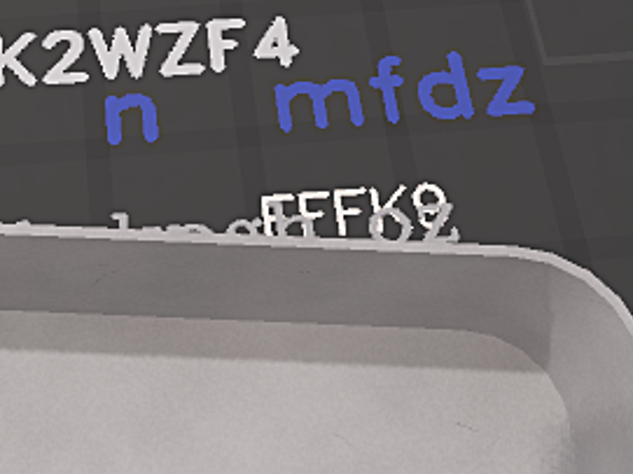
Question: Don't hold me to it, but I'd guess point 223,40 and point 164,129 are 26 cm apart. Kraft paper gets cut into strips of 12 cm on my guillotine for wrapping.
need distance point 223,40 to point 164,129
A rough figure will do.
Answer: 3 cm.

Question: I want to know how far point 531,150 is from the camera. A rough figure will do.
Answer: 28 cm.

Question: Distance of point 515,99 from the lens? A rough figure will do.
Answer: 29 cm.

